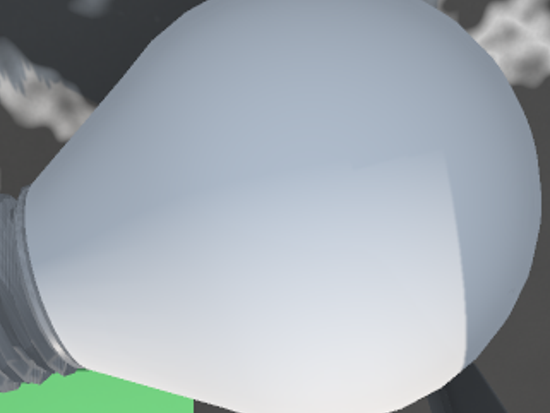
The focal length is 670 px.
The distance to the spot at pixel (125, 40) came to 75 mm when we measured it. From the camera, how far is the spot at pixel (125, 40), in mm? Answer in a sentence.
The distance from the camera to the spot at pixel (125, 40) is 75 mm.
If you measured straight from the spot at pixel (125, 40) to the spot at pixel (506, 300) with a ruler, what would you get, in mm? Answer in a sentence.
Taking depth into account, the spot at pixel (125, 40) and the spot at pixel (506, 300) are 49 mm apart.
